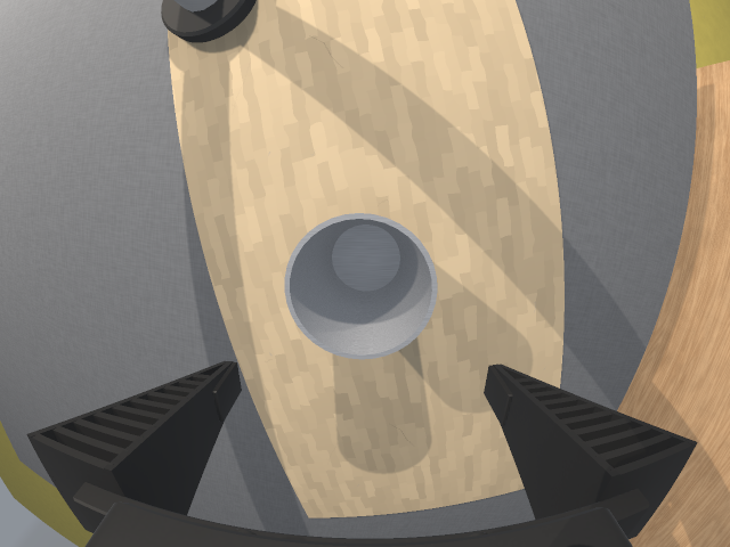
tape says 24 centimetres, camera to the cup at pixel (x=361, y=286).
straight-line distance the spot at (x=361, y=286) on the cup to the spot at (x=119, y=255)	21.7 centimetres
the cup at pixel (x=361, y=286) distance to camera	24 centimetres
